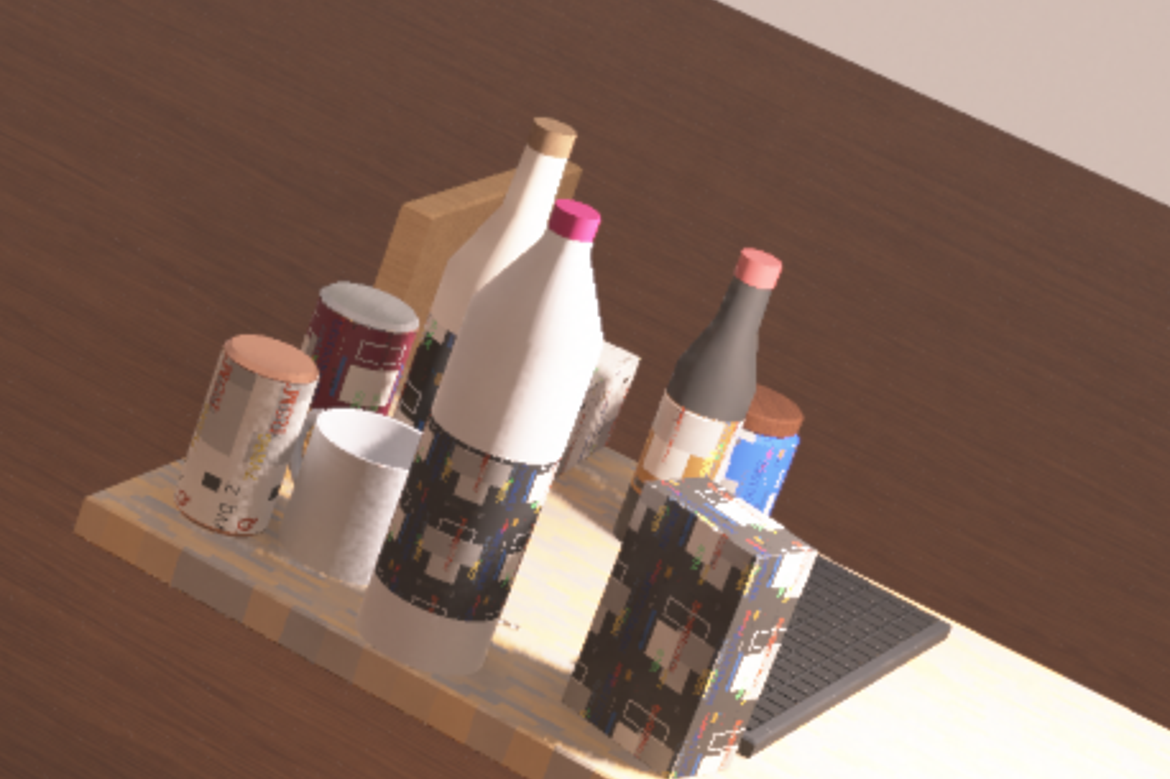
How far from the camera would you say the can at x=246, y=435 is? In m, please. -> 2.47 m, roughly.
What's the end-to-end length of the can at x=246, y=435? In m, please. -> I'd say 0.13 m.
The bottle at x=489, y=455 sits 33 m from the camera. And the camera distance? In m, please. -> Roughly 2.36 m. The 33 m figure must have the wrong number or unit.
